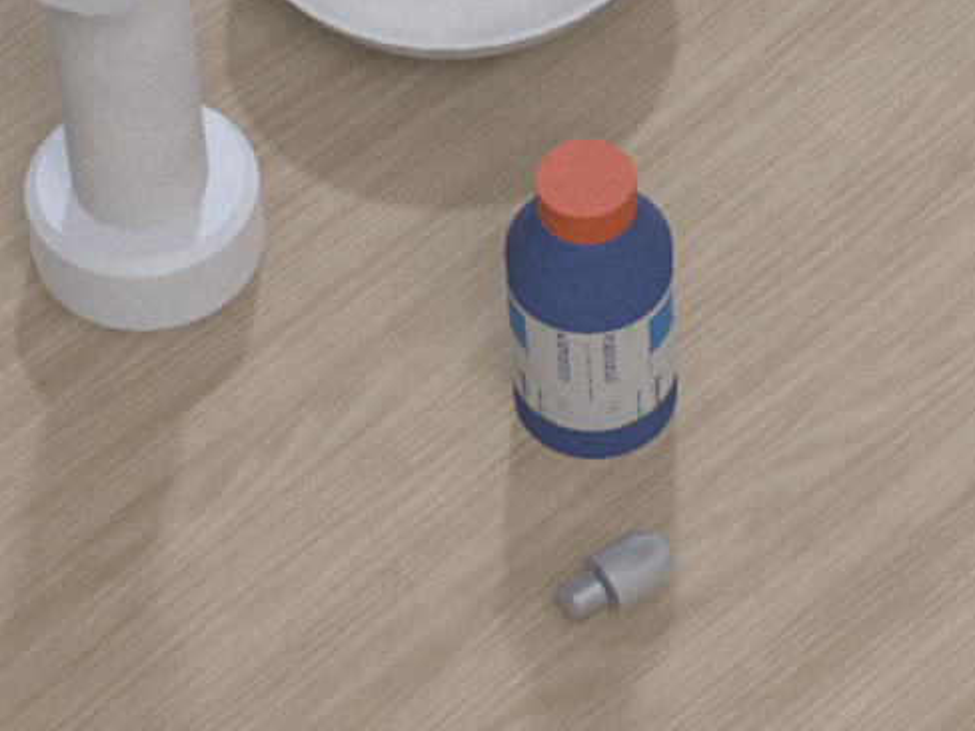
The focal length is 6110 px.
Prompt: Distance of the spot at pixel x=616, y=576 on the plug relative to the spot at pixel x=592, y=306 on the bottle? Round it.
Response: 8 centimetres

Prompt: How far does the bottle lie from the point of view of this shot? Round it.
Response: 183 centimetres

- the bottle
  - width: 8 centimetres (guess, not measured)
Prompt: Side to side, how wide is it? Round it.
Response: 5 centimetres

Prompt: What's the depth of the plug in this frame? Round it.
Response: 183 centimetres

